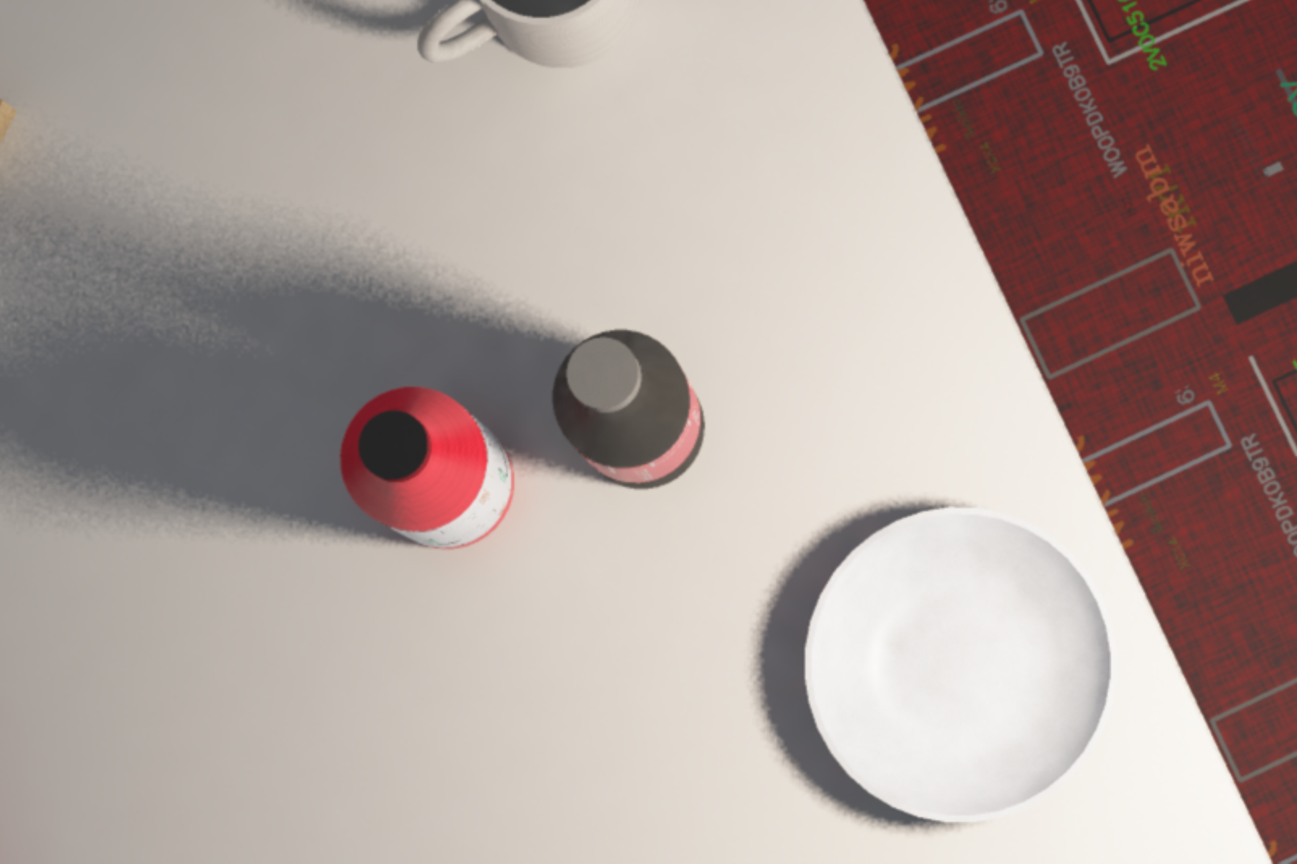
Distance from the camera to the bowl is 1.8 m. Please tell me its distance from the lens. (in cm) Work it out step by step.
Distance = 180.0 cm (given)
So the depth is 180.0 cm.
